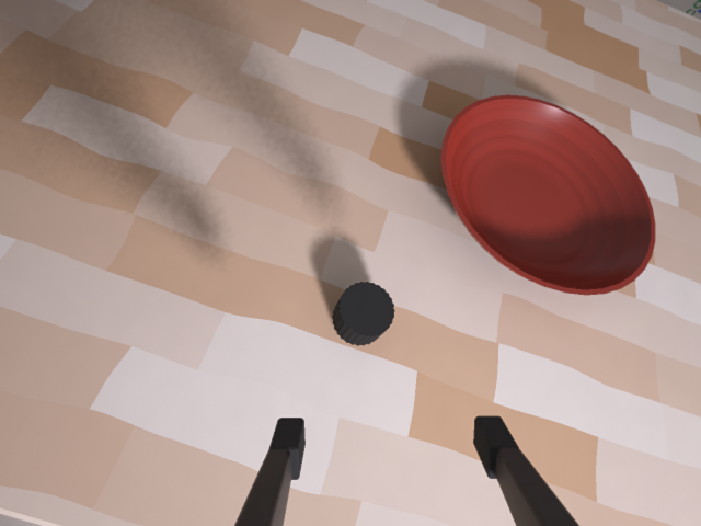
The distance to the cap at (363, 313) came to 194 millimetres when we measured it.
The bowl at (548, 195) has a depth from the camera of 273 millimetres.
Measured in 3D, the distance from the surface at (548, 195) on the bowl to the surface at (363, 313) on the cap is 162 millimetres.
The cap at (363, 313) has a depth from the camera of 194 millimetres.
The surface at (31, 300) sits 182 millimetres from the camera.
